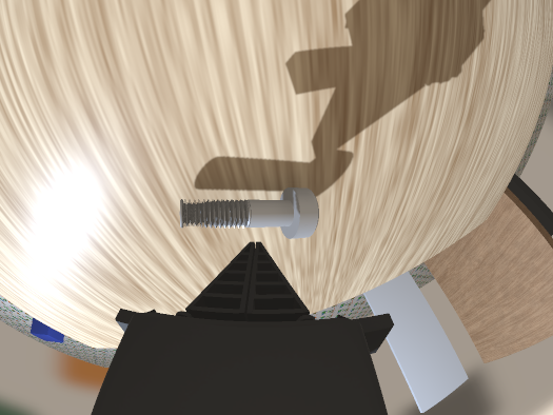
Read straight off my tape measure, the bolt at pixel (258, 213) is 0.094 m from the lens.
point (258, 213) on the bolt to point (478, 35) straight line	0.166 m.
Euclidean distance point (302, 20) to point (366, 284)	0.277 m.
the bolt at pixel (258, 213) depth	0.094 m.
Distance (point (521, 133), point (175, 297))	0.426 m.
